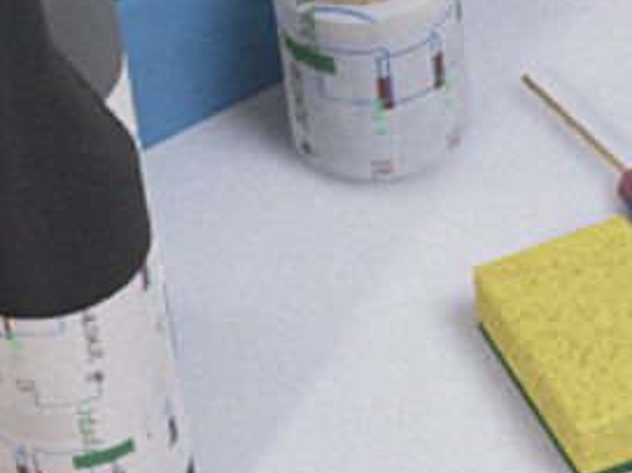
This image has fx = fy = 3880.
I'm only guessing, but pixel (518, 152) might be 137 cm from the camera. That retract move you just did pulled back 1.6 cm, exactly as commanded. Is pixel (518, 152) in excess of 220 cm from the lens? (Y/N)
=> N
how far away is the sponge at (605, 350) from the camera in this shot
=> 147 cm
